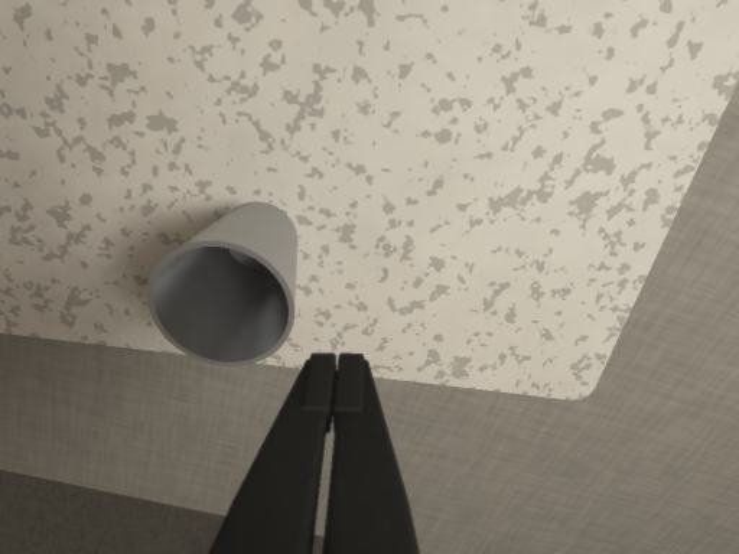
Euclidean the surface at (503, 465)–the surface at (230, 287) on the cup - 0.292 meters
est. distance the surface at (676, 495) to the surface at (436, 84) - 0.438 meters
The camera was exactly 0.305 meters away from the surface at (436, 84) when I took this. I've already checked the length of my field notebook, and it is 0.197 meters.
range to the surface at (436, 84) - 0.305 meters
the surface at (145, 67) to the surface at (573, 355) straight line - 0.392 meters
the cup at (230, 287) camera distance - 0.332 meters
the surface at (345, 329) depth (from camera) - 0.391 meters
